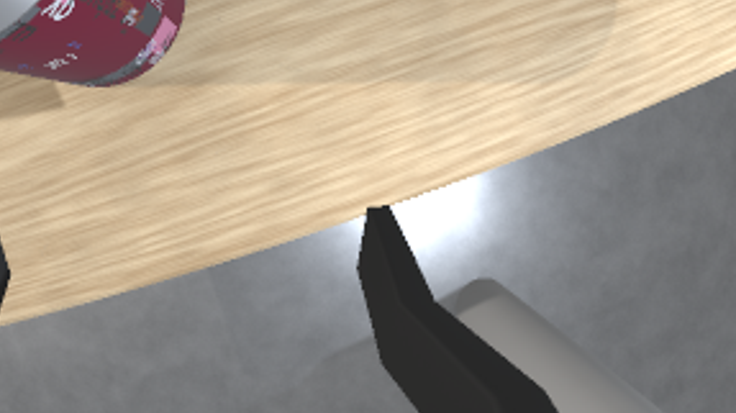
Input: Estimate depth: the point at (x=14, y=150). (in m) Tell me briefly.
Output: It's 0.211 m away.
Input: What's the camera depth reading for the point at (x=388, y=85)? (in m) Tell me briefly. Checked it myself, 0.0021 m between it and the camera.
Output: It looks closer to 0.227 m, so I'd double-check that 0.0021 m.
